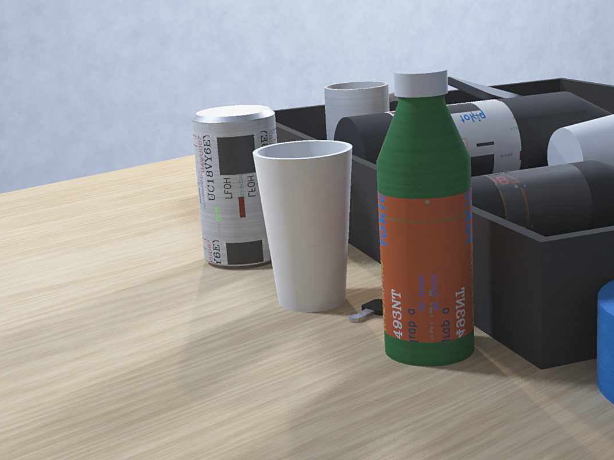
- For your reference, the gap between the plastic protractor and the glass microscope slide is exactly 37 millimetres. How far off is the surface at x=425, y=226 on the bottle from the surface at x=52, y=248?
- 441 millimetres
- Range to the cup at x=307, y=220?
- 652 millimetres
